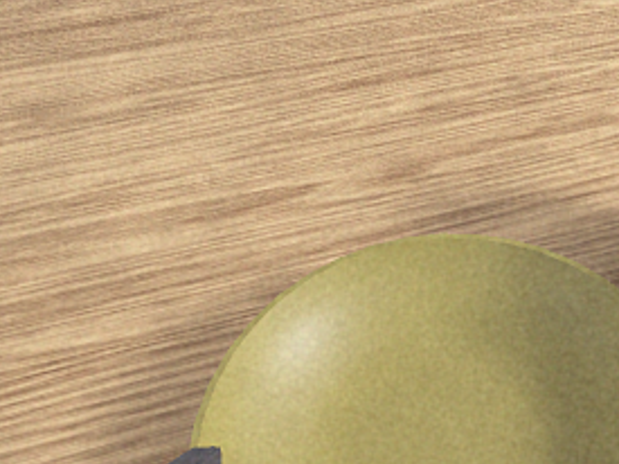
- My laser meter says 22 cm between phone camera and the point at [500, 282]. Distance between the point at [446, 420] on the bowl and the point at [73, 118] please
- around 29.8 cm
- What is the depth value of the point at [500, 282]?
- 22 cm
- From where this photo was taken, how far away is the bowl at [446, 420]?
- around 20.2 cm
